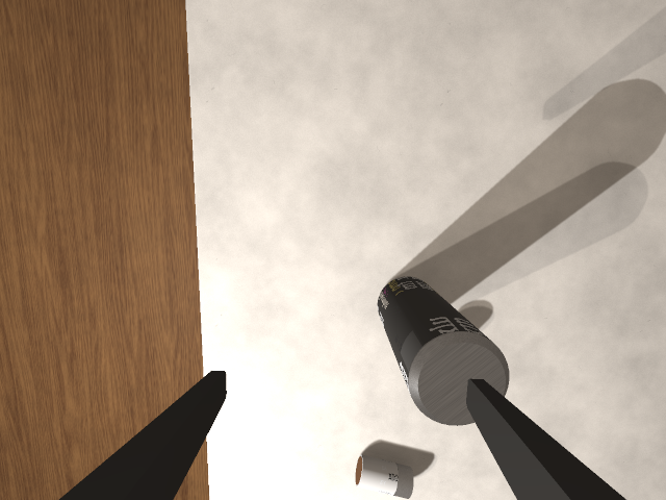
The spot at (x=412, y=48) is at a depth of 10.5in.
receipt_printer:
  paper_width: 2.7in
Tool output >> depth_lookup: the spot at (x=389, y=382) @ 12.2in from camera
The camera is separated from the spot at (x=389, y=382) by 12.2in.
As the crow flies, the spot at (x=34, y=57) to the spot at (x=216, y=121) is 48.2in.
